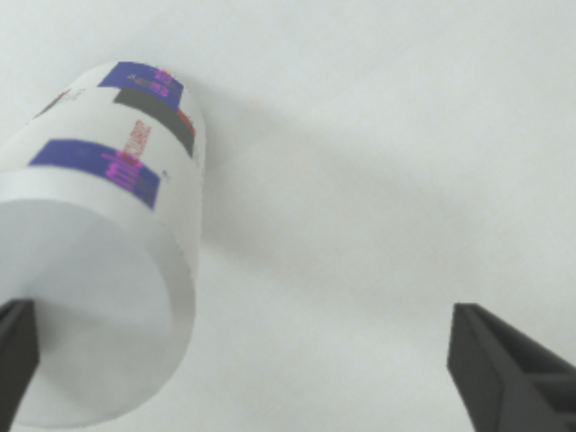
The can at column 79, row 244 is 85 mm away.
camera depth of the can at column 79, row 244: 85 mm
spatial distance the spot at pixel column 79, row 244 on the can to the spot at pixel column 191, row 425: 138 mm
